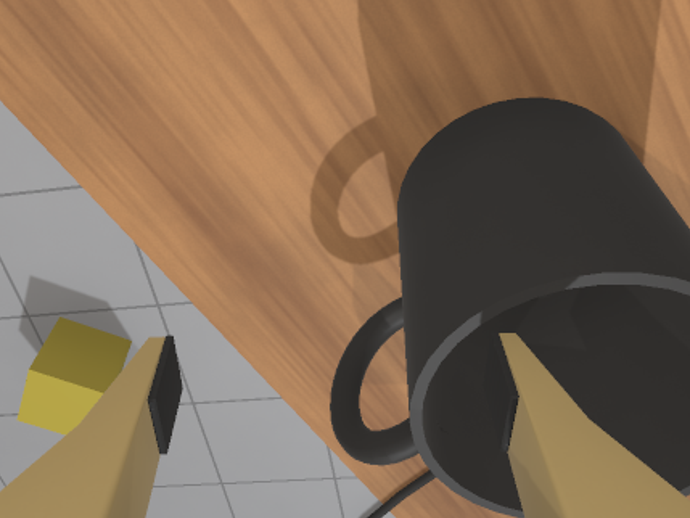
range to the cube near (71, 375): 10.3 inches
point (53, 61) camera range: 8.6 inches
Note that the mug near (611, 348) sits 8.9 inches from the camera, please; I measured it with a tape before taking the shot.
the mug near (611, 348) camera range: 8.9 inches
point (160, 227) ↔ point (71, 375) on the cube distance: 2.7 inches
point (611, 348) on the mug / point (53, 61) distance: 8.1 inches
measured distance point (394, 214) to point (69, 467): 6.1 inches
